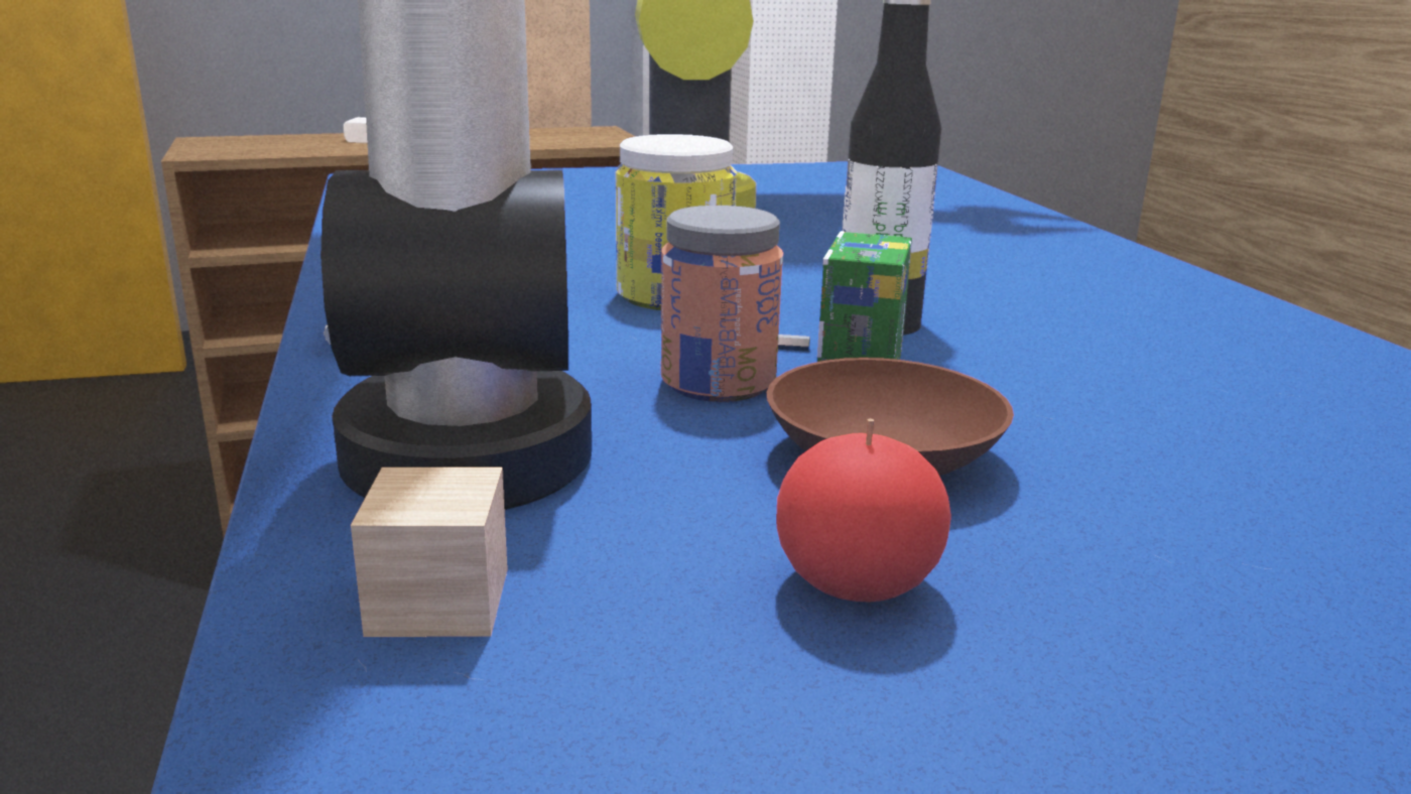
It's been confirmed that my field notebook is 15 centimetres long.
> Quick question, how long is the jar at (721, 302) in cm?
about 11.2 centimetres
